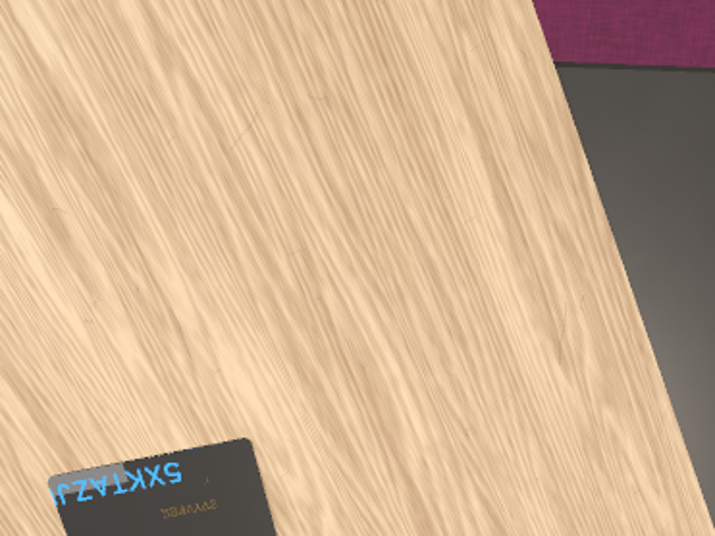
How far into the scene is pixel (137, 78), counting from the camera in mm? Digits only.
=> 294
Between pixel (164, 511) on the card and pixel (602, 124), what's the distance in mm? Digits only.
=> 239
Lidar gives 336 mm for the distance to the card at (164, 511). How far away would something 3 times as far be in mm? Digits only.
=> 1008
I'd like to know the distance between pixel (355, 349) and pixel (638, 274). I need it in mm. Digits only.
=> 119
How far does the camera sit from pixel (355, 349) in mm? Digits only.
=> 320
